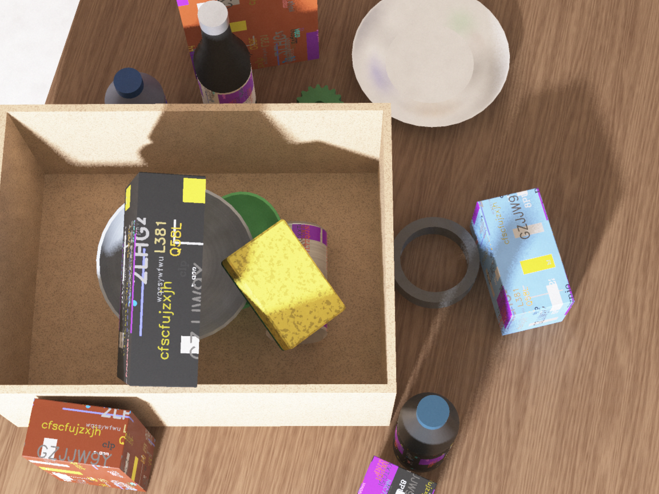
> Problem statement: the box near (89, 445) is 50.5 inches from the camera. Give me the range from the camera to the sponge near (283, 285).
About 54.2 inches.
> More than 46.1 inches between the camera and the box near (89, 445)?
Yes.
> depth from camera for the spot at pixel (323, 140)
About 58.3 inches.
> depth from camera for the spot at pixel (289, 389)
About 50.9 inches.
